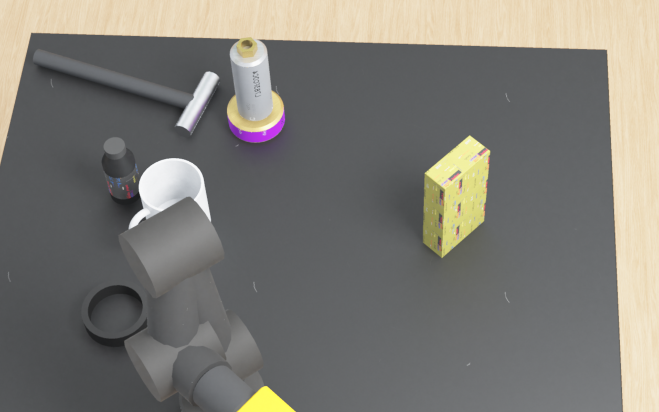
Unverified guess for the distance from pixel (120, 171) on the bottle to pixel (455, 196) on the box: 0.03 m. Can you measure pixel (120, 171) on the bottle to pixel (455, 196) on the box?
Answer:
0.48 m
